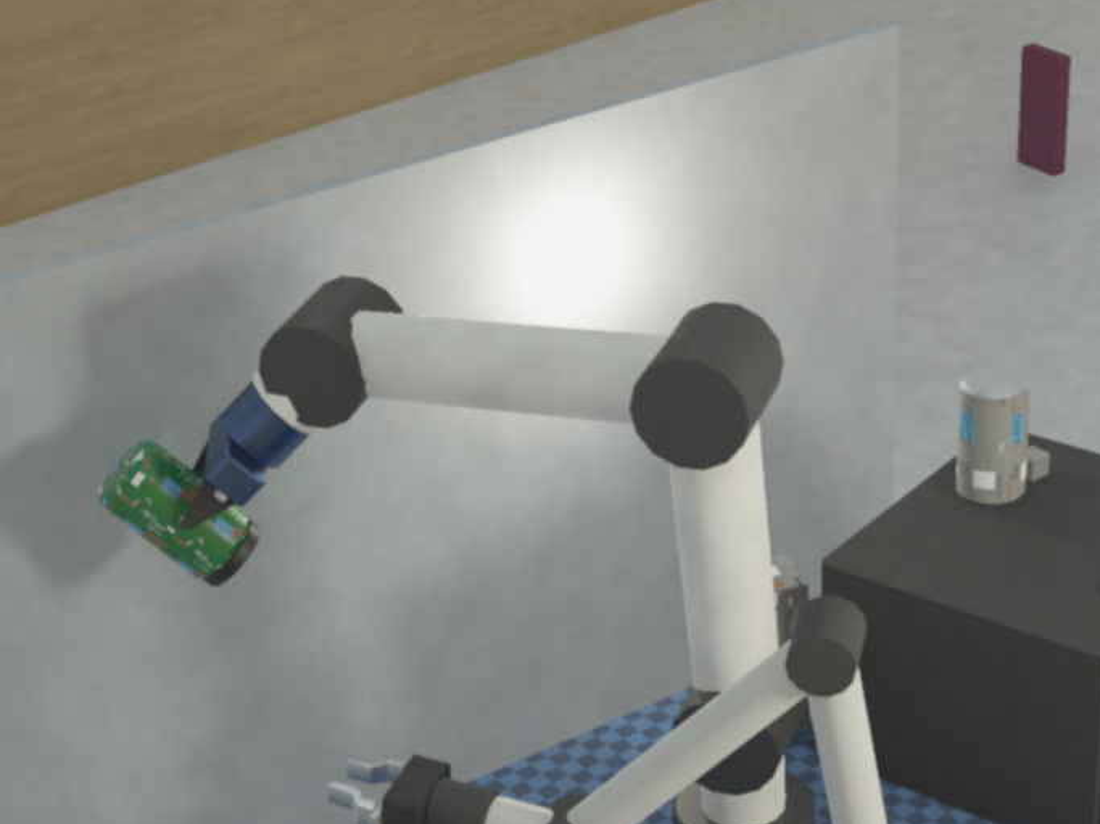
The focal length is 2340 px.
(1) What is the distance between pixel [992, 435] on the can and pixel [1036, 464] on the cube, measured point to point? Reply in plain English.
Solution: Roughly 0.1 m in a straight line.
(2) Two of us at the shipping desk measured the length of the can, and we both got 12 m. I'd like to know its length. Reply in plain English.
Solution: About 0.13 m, going by the photo. Is 12 m a typo?
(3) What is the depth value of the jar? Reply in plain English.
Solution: Approximately 2.17 m.
